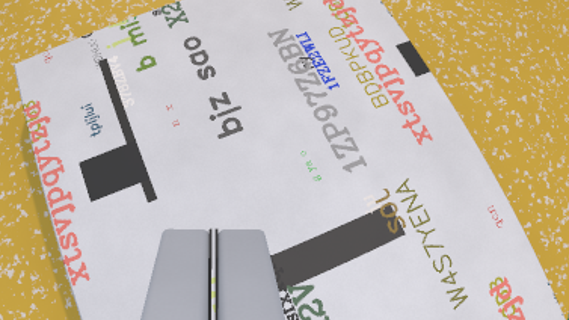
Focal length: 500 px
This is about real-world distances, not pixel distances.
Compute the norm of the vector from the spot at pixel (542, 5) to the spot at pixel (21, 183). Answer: ~360 millimeters
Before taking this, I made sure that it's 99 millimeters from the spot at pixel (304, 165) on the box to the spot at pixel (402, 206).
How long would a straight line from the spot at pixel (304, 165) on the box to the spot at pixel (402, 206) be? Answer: 99 millimeters
